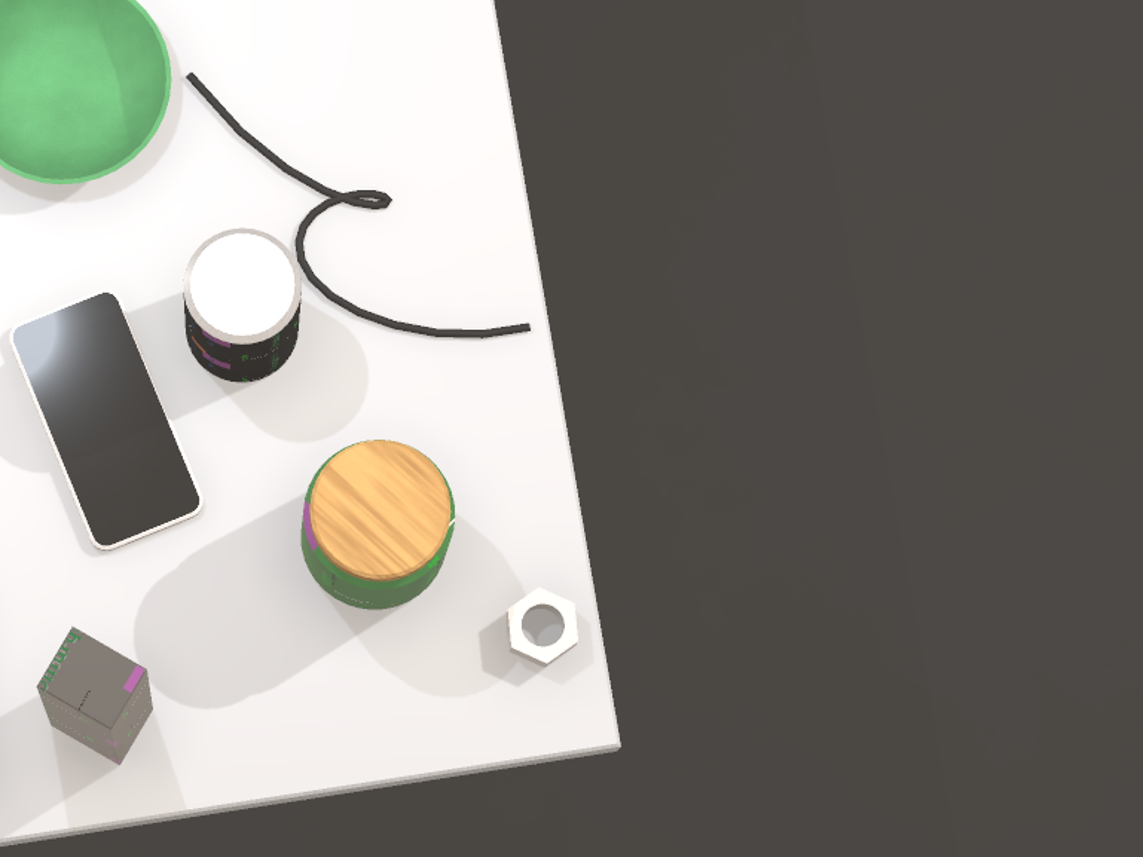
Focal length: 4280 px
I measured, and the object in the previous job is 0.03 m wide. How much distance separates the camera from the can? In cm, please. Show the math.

Actual size ≈ 6.4 cm
Endpoints: (185, 305), (299, 305)
Size in the image = 299 - 185 = 114 px
Depth = focal length × actual size / size in the image = 4280 × 6.4 / 114 = 240.3 cm
